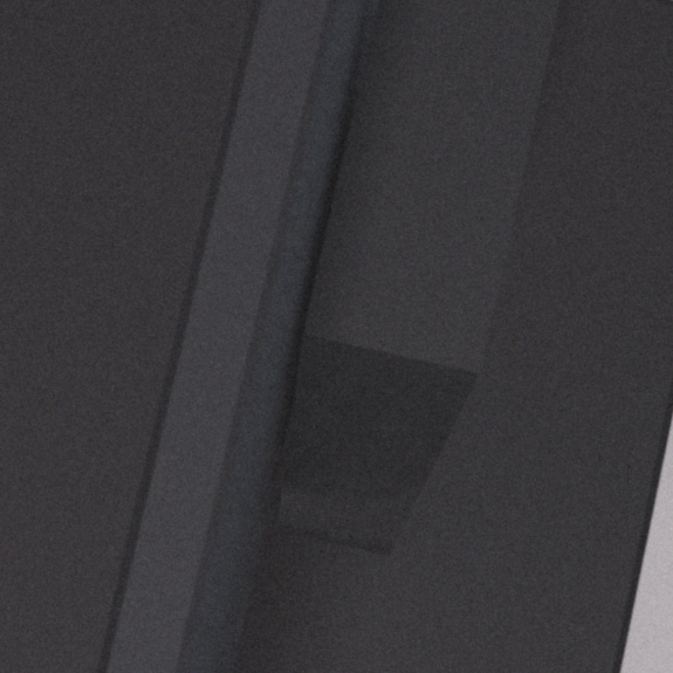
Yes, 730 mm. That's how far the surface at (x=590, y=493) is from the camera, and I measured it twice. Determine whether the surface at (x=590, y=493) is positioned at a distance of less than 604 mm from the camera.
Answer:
nope
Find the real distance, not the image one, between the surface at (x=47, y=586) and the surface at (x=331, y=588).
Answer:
62 mm
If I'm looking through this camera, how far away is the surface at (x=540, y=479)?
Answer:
730 mm
